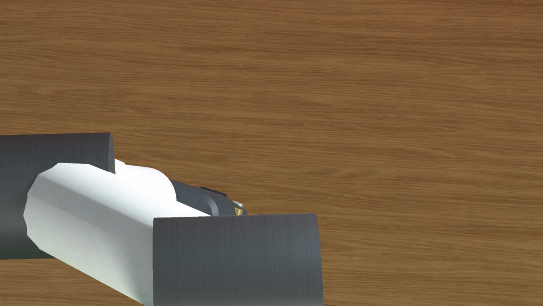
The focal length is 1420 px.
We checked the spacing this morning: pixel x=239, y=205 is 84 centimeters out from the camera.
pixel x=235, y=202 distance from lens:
84 centimeters.
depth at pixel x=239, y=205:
84 centimeters.
